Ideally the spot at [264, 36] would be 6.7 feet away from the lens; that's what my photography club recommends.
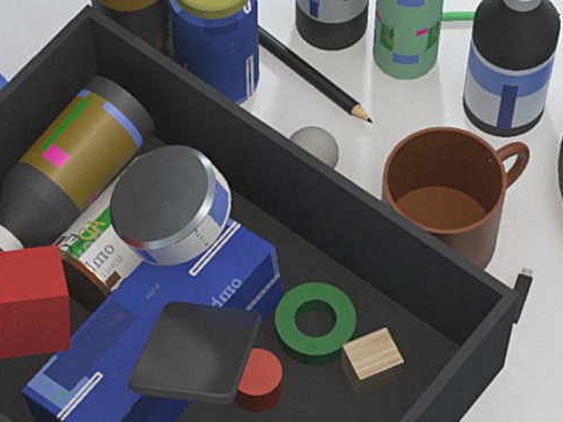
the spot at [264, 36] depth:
5.4 feet
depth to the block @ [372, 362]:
4.9 feet
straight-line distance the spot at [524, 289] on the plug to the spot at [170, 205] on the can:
1 foot
